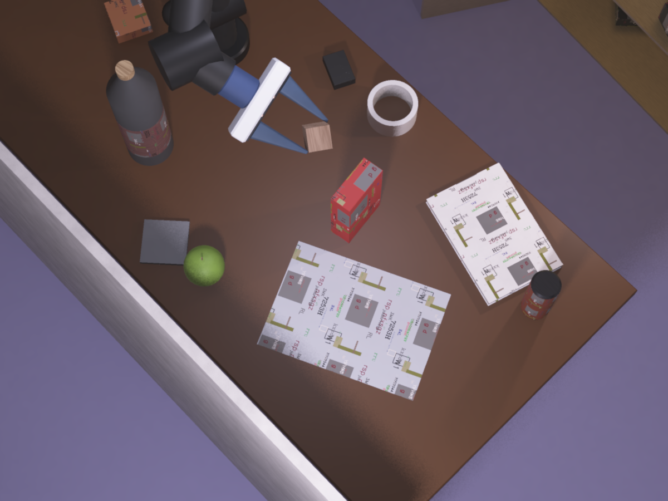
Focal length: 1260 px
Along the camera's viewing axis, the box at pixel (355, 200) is 2.17m out.
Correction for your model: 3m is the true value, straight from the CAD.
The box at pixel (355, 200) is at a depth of 3m.
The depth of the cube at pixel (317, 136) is 2.74m.
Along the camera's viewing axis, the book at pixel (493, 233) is 3.19m out.
